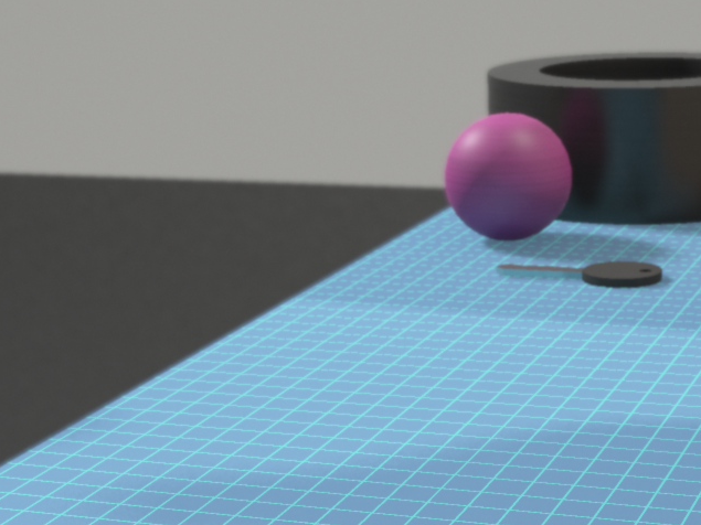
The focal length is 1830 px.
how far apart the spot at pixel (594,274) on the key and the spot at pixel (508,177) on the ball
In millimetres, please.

57 mm

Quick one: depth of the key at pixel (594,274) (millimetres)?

552 mm

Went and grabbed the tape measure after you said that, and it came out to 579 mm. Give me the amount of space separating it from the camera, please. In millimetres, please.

579 mm

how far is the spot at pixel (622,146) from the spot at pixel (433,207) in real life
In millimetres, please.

4815 mm

